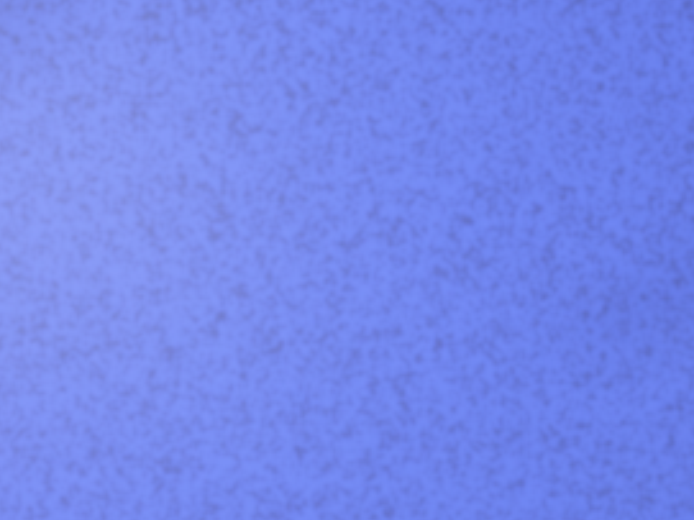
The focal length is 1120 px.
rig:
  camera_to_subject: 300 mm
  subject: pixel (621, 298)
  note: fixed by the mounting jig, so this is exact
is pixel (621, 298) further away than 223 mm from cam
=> Yes
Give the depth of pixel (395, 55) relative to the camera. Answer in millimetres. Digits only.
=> 290
